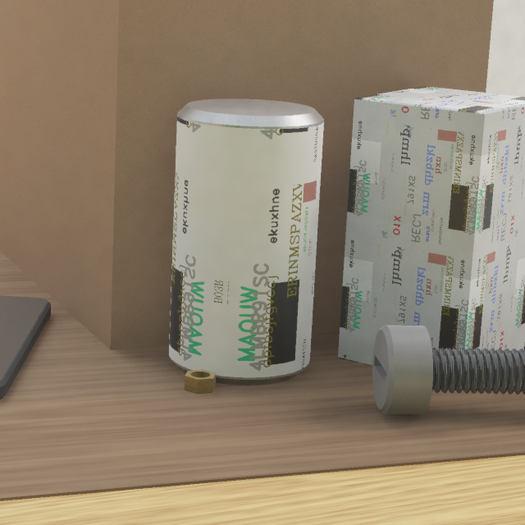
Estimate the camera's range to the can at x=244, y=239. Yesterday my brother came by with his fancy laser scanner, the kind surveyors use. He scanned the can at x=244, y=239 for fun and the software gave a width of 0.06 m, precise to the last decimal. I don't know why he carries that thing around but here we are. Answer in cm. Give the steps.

True size = 6.0 cm (given)
Opposite edges: (173, 238), (315, 245)
Size in pixels = √((315 − 173)² + (245 − 238)²) = 142 px
Focal length ≈ 1430 px
Depth = focal length × true size / size in pixels = 1430 × 6.0 / 142 = 60.4 cm
